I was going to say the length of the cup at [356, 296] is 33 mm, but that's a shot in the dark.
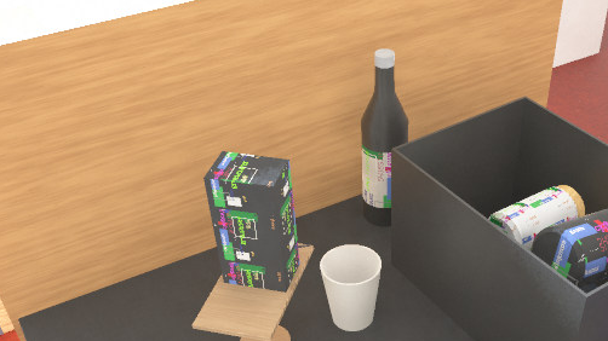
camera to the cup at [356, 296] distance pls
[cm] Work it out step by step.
True size: about 12.6 cm
Opposite edges: (350, 244), (350, 330)
Size in the image = 330 - 244 = 86 px
Focal length: about 770 px
Distance = focal length * true size / size in the image = 770 * 12.6 / 86 = 112.8 cm
